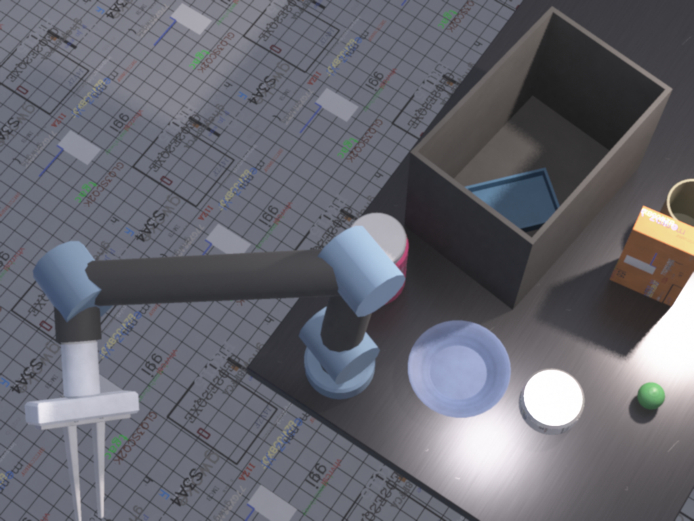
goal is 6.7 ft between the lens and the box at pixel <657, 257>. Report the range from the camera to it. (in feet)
5.6

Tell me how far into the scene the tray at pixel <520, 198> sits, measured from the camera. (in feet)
6.1

